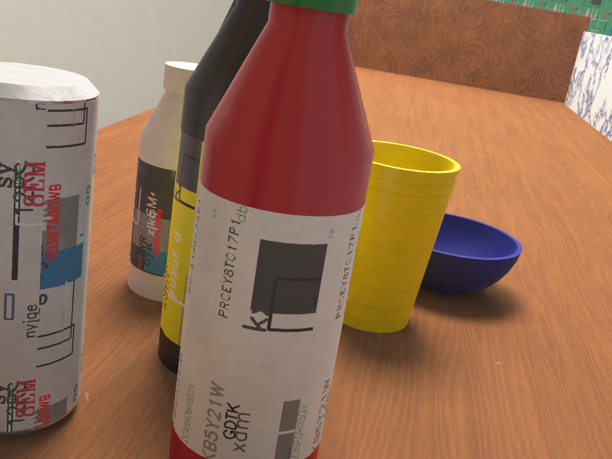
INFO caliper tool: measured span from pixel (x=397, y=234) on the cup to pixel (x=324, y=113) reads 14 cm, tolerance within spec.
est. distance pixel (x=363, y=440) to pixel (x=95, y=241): 19.8 cm
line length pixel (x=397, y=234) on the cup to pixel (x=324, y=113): 14 cm
